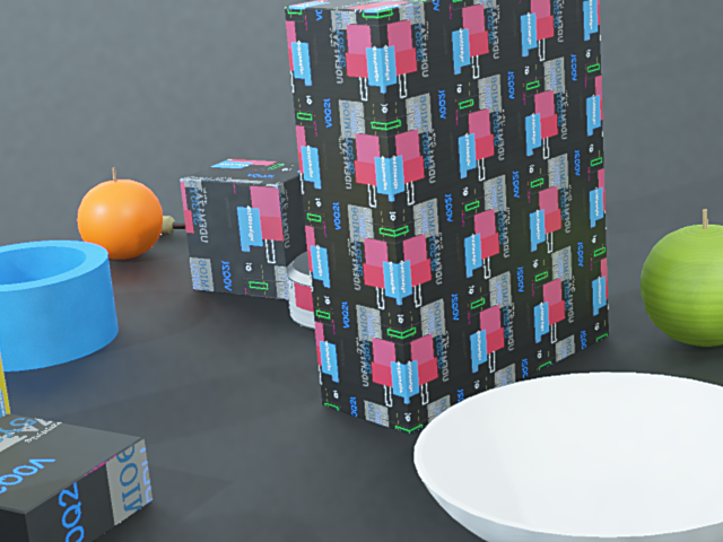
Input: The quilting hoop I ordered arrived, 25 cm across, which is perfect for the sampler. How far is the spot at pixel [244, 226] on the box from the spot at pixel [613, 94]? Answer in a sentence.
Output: The 3D distance between the spot at pixel [244, 226] on the box and the spot at pixel [613, 94] comes to 66.2 cm.
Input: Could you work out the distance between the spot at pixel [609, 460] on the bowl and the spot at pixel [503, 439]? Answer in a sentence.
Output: The vector from the spot at pixel [609, 460] on the bowl to the spot at pixel [503, 439] has a length of 4.7 cm.
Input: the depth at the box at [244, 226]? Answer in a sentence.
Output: The camera is separated from the box at [244, 226] by 89.3 cm.
